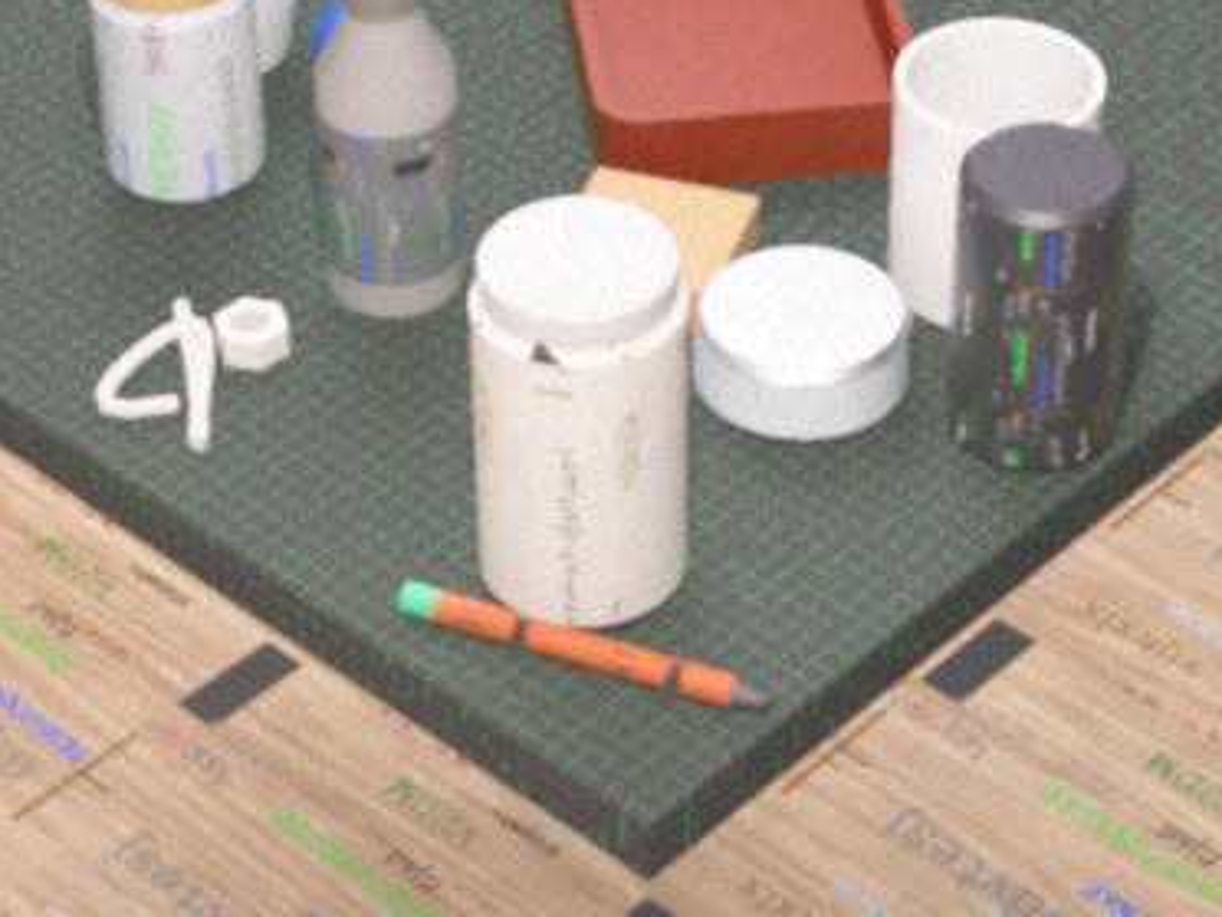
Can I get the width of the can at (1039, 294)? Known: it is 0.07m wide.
0.07m
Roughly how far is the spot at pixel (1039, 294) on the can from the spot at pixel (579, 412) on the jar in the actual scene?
0.21m
